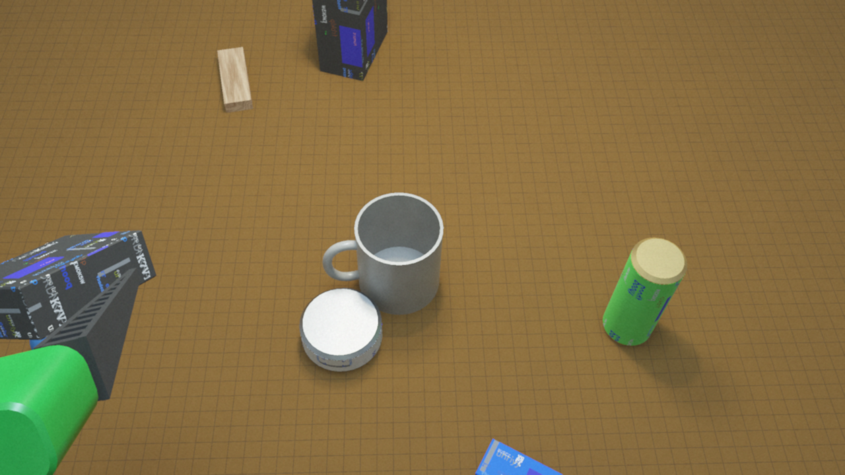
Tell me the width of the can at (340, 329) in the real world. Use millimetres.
84

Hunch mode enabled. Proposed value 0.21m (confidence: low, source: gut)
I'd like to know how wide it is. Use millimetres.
84

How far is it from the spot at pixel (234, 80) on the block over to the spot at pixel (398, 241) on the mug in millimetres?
336

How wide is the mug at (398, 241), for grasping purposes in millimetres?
106

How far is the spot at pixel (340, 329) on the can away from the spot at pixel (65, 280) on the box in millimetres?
408

